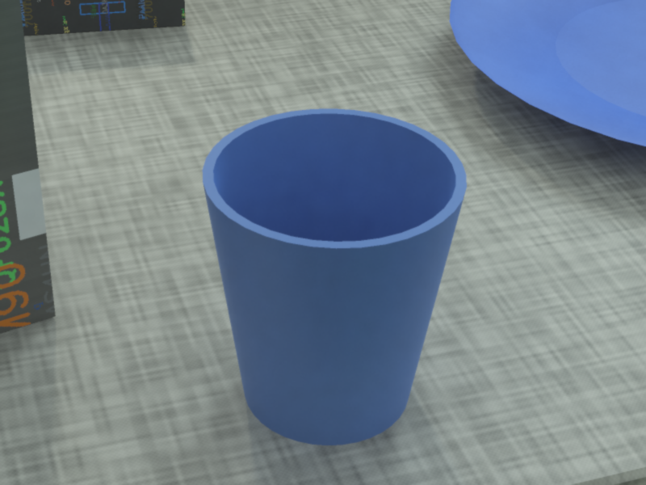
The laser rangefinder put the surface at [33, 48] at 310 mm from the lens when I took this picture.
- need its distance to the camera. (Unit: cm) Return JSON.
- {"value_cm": 31}
